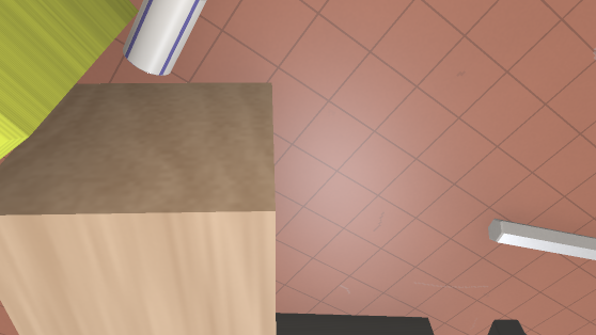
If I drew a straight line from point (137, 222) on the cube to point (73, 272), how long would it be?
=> 1.6 cm
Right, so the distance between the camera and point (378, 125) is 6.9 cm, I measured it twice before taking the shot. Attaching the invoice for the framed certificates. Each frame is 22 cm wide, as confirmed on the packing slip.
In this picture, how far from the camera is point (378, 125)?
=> 6.9 cm
